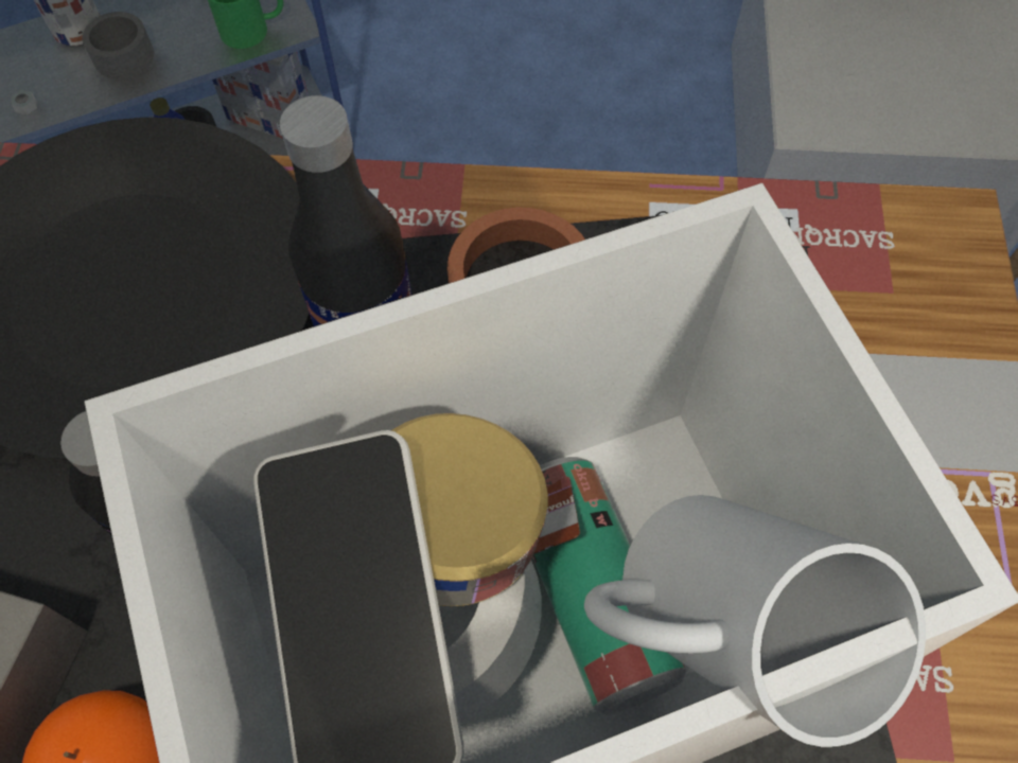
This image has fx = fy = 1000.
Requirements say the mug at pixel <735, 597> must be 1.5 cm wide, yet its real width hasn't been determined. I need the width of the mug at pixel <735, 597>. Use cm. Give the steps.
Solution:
Depth ≈ 35.5 cm
Edge pixels: (722, 689), (812, 528)
Size in the image = sqrt((812 - 722)^2 + (689 - 528)^2) = 184 px
Actual size = depth * size in the image / focal length = 35.5 * 184 / 1000 = 6.5 cm
